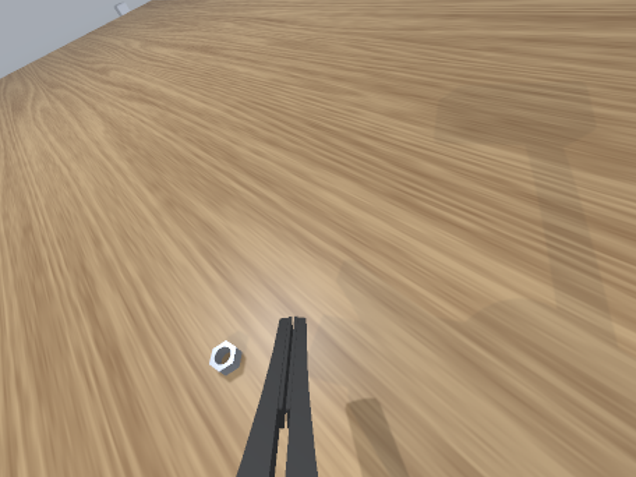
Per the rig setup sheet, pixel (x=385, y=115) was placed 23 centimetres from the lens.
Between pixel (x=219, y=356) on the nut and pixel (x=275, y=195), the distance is 10 centimetres.
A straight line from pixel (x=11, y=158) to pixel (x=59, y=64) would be 46 centimetres long.
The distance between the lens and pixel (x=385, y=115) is 23 centimetres.
